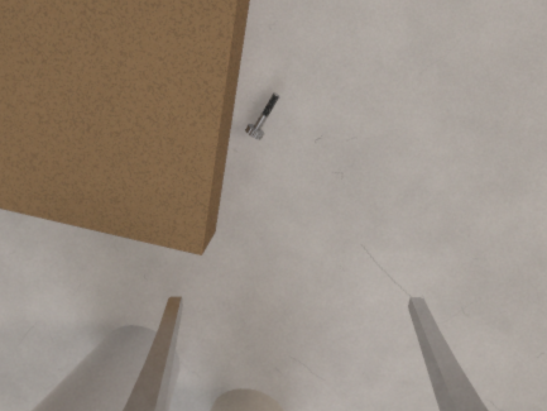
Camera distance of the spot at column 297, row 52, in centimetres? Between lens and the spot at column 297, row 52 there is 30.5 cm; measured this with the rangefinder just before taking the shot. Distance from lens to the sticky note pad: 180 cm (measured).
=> 30.5
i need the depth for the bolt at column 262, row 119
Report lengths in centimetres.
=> 31.5
